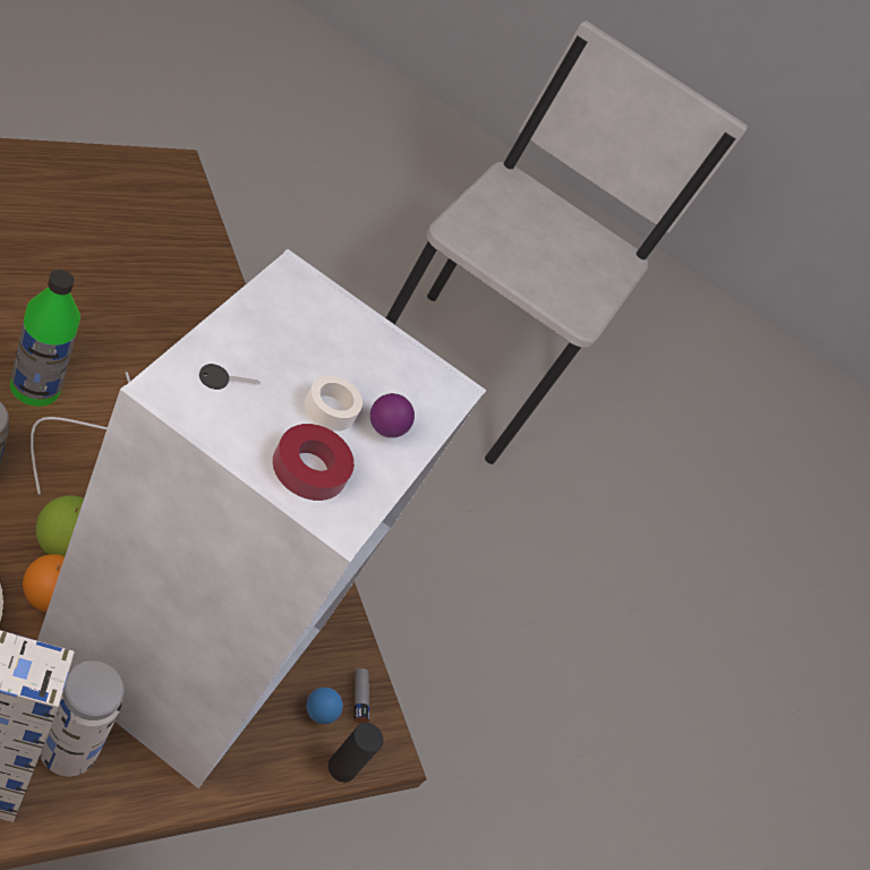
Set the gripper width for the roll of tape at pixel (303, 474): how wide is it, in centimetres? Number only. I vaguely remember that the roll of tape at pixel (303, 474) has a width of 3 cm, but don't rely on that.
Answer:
6.5
